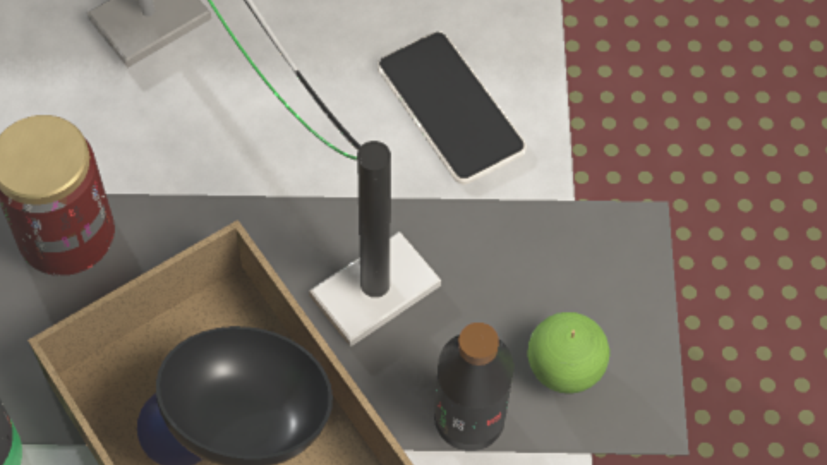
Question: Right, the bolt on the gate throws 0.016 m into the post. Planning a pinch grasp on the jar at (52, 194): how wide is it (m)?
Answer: 0.08 m, roughly.

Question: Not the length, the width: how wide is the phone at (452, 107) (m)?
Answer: I'd estimate 0.08 m.

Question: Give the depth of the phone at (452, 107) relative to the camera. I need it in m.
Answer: Its depth is about 1.52 m.

